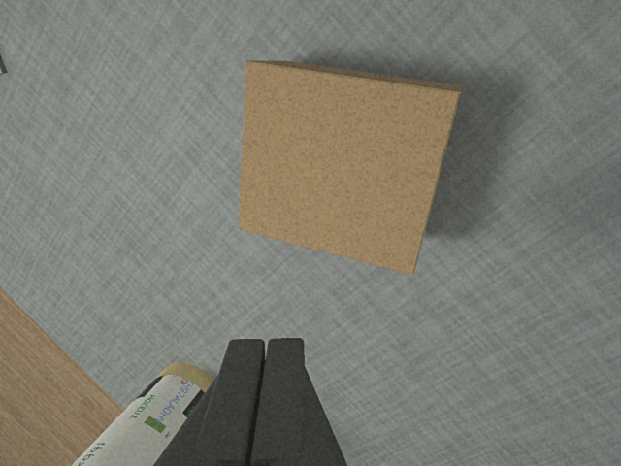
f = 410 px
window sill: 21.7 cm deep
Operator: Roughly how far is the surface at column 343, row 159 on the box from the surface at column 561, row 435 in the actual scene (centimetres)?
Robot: 21.9 cm
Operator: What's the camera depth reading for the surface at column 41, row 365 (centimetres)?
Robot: 168.2 cm
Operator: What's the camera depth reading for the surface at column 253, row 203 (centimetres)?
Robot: 20.3 cm
